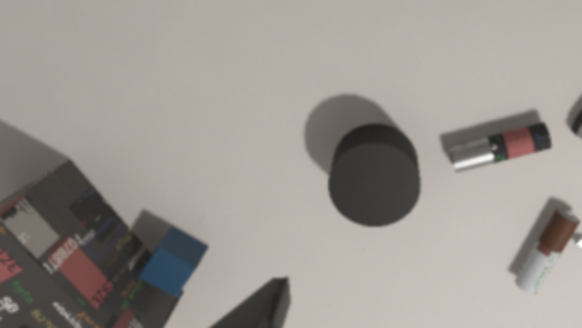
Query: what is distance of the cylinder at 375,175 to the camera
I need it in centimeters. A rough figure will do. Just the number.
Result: 26
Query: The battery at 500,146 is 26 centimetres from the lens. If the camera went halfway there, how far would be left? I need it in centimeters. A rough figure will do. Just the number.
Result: 13
